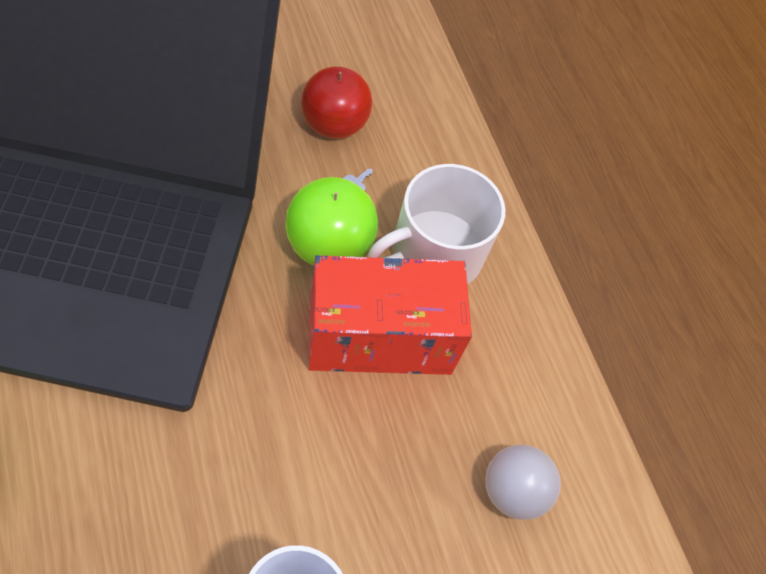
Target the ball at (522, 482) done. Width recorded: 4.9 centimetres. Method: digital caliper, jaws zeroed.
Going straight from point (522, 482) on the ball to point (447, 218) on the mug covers 24 centimetres.
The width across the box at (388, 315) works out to 11.2 centimetres.
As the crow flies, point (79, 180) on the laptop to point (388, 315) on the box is 28.8 centimetres.
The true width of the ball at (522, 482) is 4.9 centimetres.
